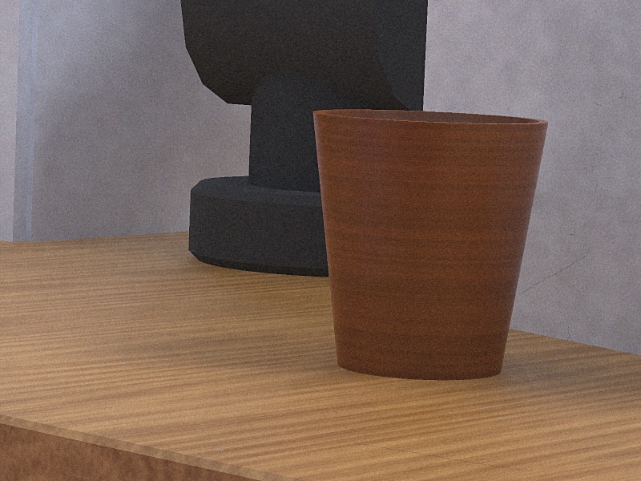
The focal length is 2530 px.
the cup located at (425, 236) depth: 0.802 m
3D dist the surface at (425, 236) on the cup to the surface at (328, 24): 0.307 m
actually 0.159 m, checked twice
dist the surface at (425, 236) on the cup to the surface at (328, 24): 0.159 m
